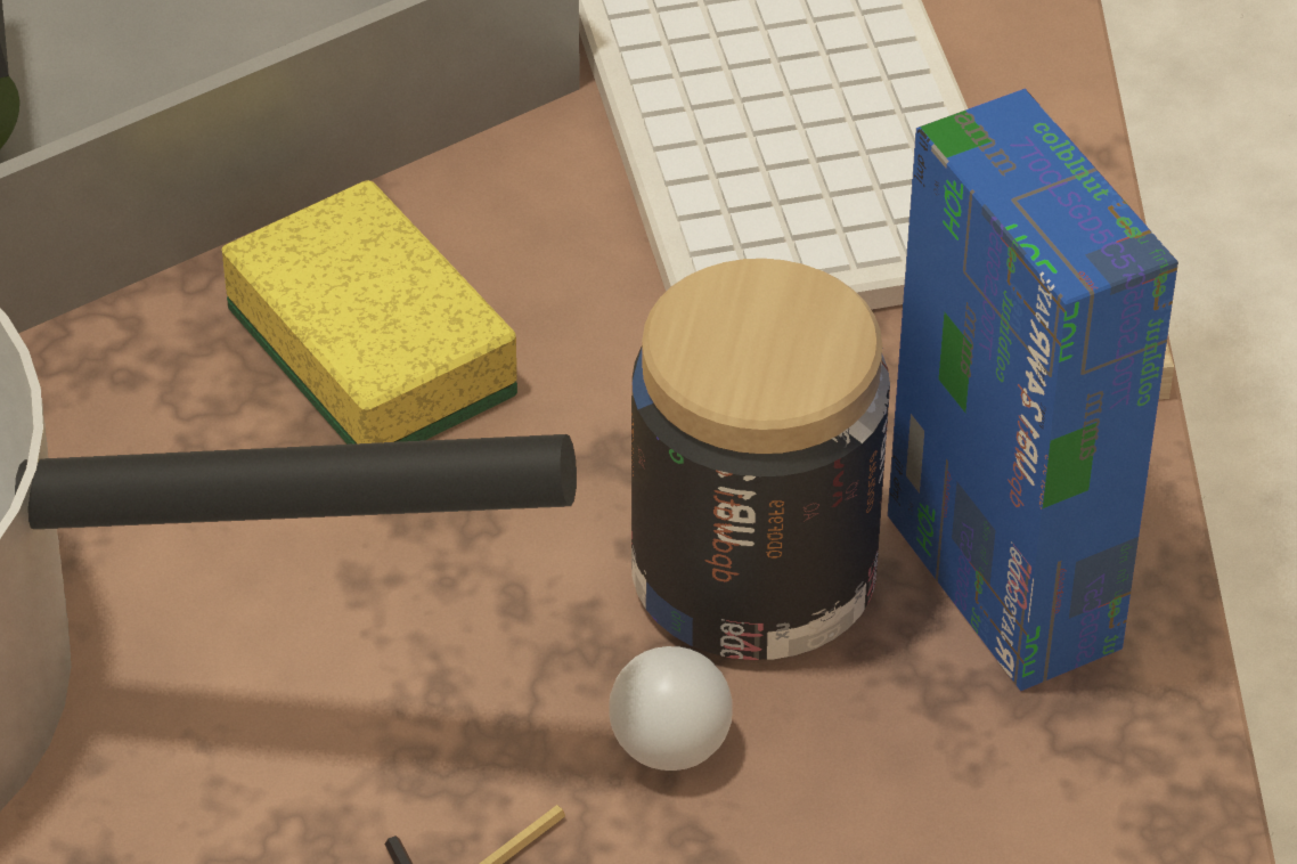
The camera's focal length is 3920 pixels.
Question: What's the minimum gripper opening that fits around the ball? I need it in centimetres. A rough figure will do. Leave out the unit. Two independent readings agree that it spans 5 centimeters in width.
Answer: 5

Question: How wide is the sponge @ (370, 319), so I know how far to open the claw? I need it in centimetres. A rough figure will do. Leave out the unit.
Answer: 9

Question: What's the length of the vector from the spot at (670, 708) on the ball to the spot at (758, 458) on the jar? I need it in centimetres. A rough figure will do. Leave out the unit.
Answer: 11

